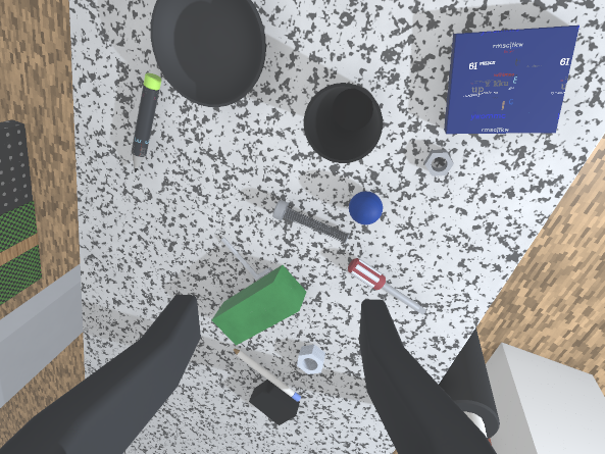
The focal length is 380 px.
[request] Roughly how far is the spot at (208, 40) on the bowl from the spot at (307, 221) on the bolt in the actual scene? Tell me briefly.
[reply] Roughly 236 millimetres in a straight line.
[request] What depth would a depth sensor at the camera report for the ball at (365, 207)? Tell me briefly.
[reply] I'd say 424 millimetres.
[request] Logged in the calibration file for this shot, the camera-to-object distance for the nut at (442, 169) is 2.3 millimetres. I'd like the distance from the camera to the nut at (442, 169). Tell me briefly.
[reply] I think there's been a mix-up: it looks like 414 millimetres, not 2.3 millimetres.
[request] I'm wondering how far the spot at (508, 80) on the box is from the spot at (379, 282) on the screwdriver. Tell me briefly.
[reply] 264 millimetres or so.
